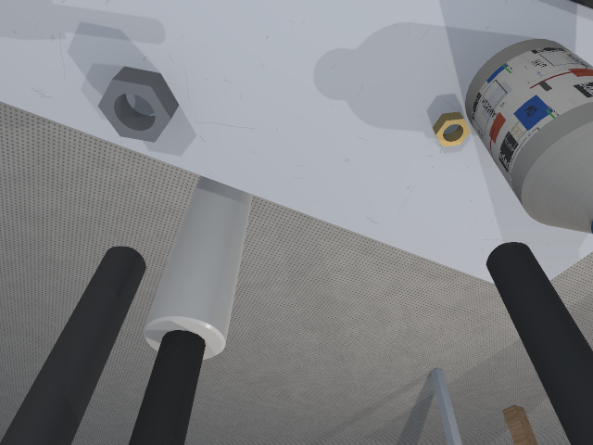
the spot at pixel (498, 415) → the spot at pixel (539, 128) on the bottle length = 2.604 m
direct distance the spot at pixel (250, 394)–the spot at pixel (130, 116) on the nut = 2.161 m
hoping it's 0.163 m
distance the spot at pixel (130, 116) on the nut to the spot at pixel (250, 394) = 2.161 m
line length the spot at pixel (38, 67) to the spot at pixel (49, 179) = 1.09 m
